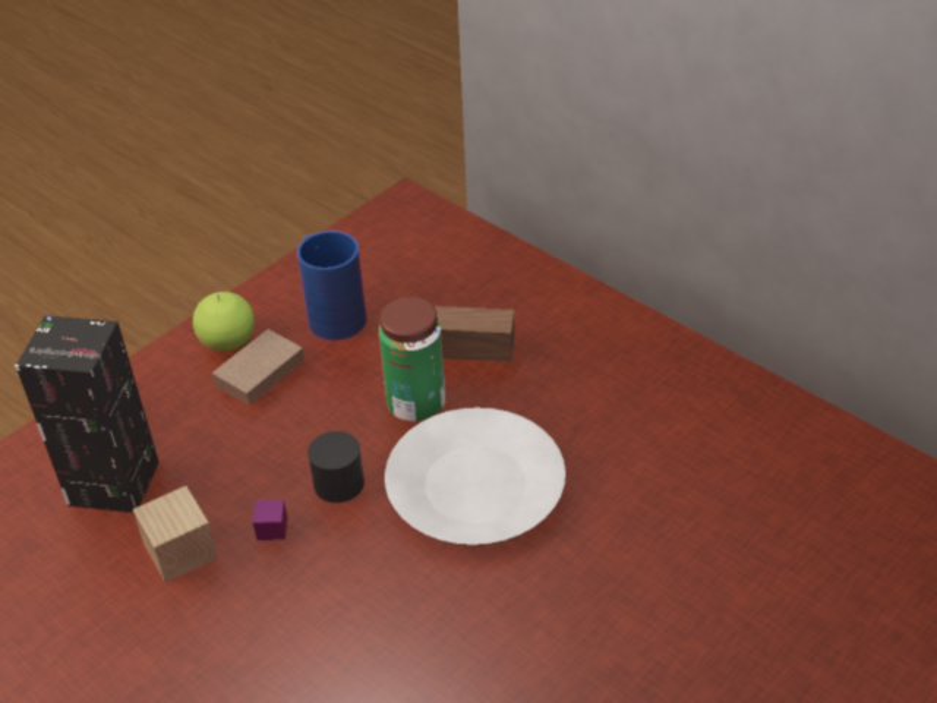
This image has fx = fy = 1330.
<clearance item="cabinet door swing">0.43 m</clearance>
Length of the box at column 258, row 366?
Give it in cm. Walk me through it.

Distance from the camera ≈ 146.0 cm
Edge pixels: (228, 391), (289, 341)
Span in pixels = √((289 - 228)² + (391 - 341)²) = 79 px
Real span = distance from the camera · span in pixels / focal length = 146.0 · 79 / 1330 = 8.7 cm
